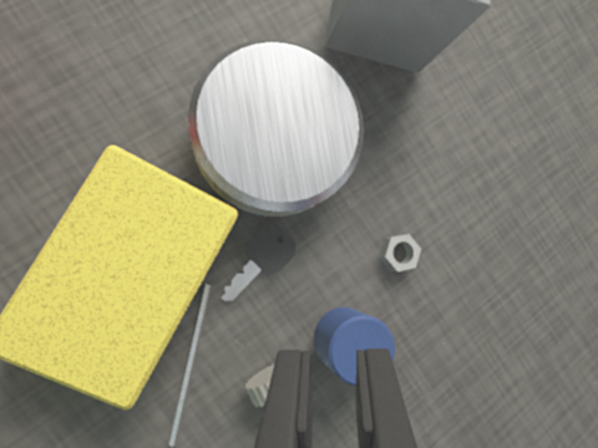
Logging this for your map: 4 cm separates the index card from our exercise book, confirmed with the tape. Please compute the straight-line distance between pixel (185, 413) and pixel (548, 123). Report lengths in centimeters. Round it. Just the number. 28
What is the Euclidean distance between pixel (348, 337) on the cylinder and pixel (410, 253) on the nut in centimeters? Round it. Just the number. 7
